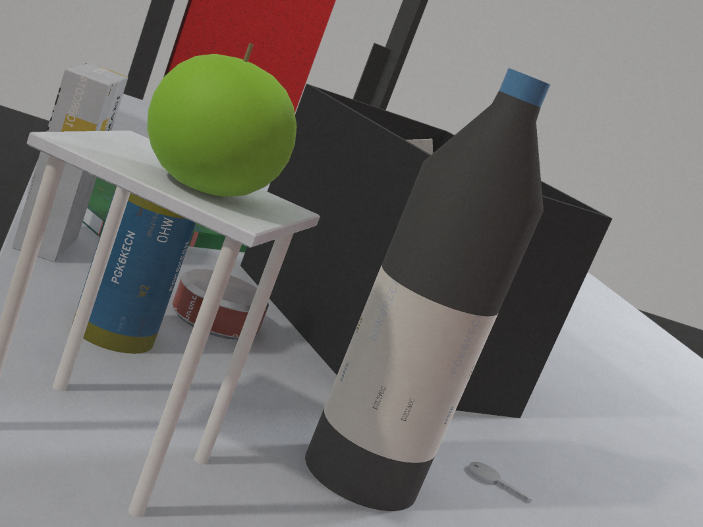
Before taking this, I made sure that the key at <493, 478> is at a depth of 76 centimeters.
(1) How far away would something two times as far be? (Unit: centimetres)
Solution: 152
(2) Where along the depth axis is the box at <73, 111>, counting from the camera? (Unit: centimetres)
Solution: 82.5
